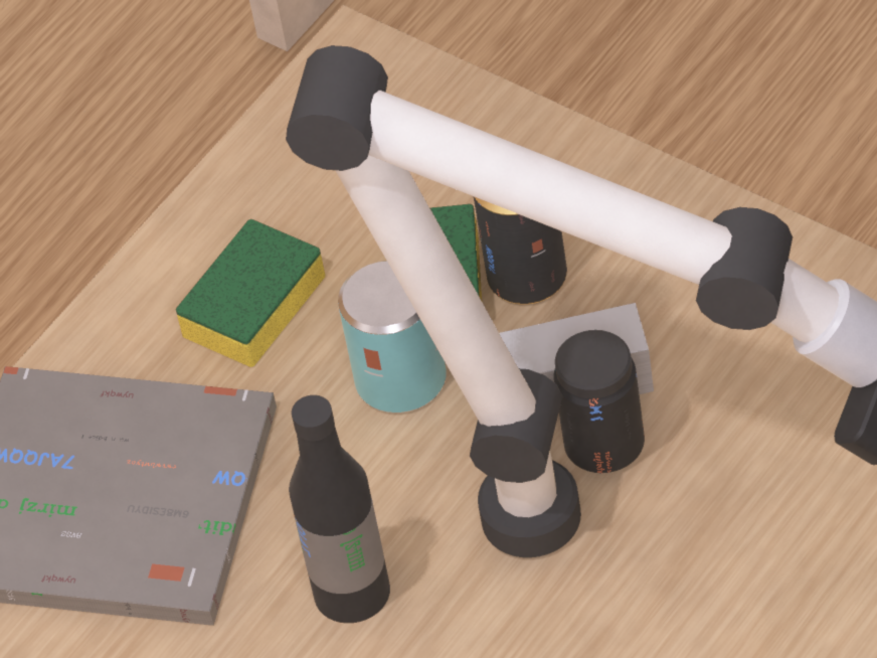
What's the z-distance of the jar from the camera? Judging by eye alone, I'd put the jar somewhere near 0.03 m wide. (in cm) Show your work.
True size: about 6.1 cm
Opposite edges: (561, 406), (638, 395)
Size in pixels = sqrt((638 - 561)^2 + (406 - 395)^2) = 78 px
Focal length: about 4460 px
Distance = focal length * true size / size in pixels = 4460 * 6.1 / 78 = 348.8 cm
